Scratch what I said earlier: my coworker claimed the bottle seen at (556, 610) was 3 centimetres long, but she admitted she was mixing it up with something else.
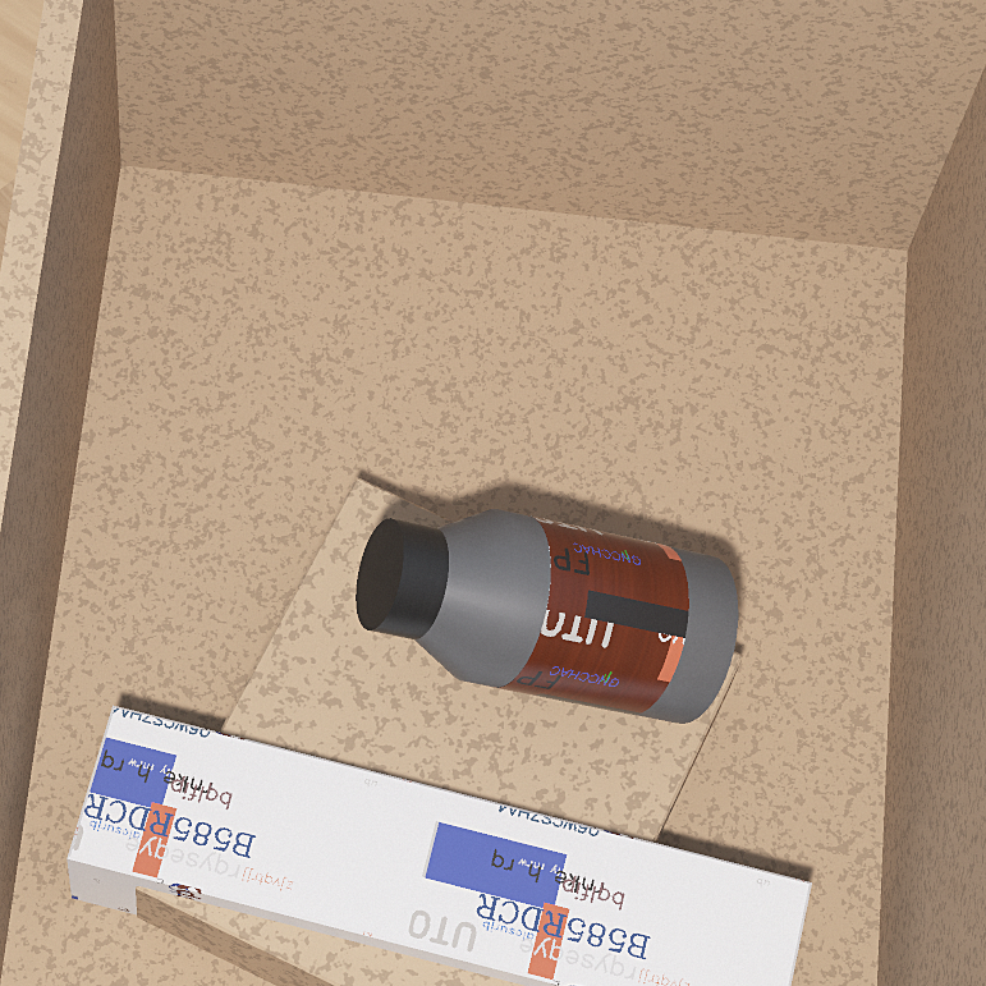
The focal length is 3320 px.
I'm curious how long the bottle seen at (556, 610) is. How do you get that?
Depth ≈ 87.8 cm
Opposite edges: (358, 571), (734, 646)
Size in the image = sqrt((734 - 358)^2 + (646 - 571)^2) = 383 px
Physical size = depth * size in the image / focal length = 87.8 * 383 / 3320 = 10.1 cm
